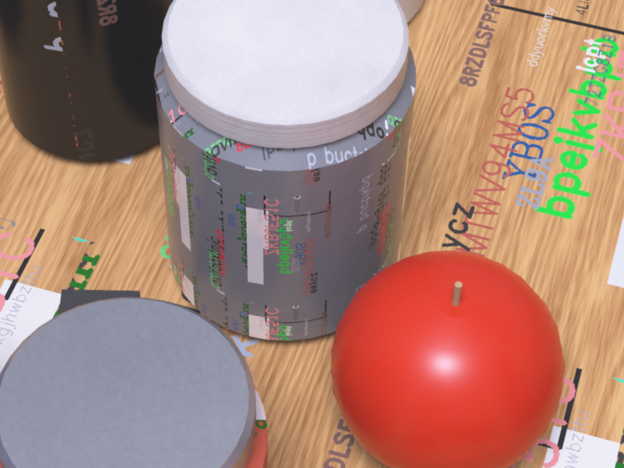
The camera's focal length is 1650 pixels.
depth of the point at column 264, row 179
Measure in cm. 53.4 centimeters
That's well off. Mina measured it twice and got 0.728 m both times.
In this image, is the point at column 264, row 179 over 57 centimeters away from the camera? Yep
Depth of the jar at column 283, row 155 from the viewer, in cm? 72.2 centimeters
